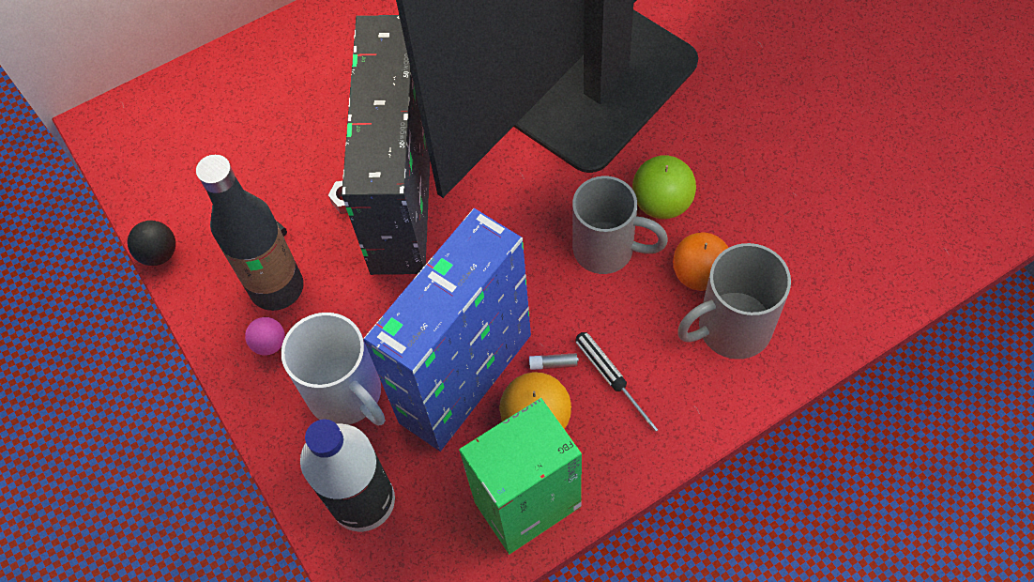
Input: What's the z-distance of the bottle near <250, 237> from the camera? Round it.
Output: Somewhere near 107 centimeters.
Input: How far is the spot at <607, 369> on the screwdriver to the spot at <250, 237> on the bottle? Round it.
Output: It comes to 38 centimeters.
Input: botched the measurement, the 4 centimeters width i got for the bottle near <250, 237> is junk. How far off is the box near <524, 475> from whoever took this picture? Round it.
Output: Somewhere near 95 centimeters.
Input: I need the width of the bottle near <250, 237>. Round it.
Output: Looks like 6 centimeters.
